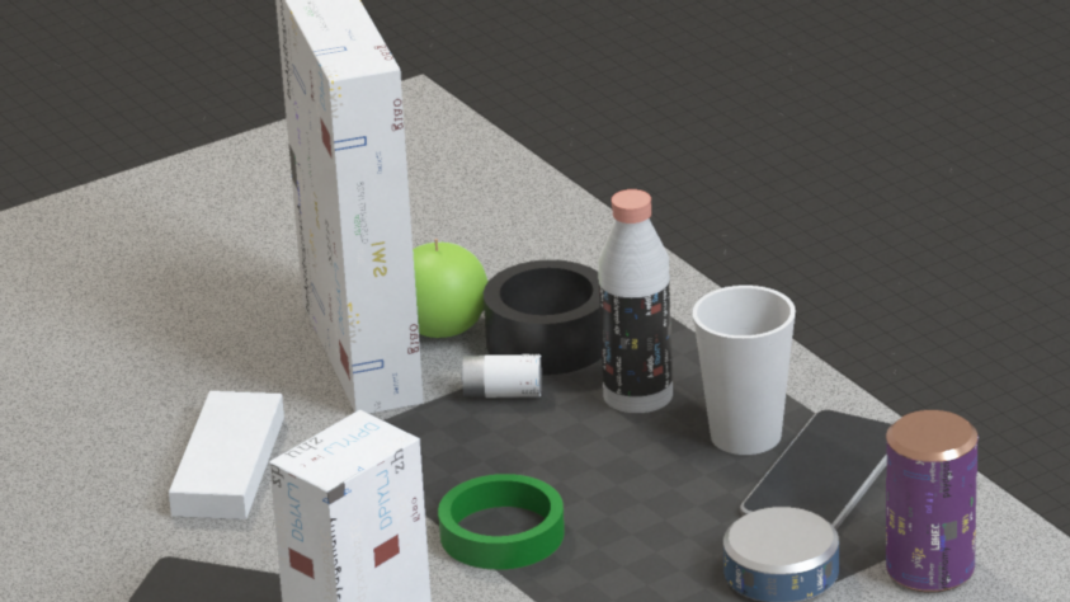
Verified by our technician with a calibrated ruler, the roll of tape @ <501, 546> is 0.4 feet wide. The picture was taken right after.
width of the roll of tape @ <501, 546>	0.4 feet
